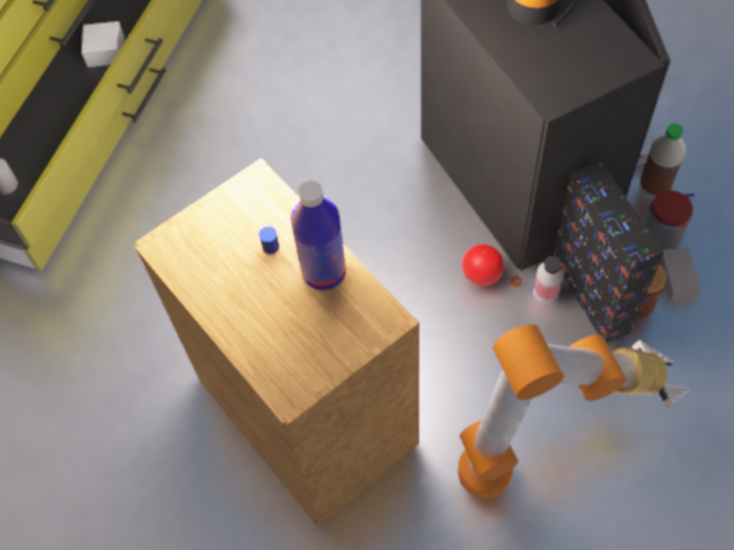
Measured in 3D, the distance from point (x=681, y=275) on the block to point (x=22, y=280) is 1.26 metres.
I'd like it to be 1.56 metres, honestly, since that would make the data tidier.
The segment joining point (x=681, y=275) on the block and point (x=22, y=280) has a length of 1.26 metres.
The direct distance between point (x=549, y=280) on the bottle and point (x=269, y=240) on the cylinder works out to 0.64 metres.
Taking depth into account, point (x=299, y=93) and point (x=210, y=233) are 0.8 metres apart.
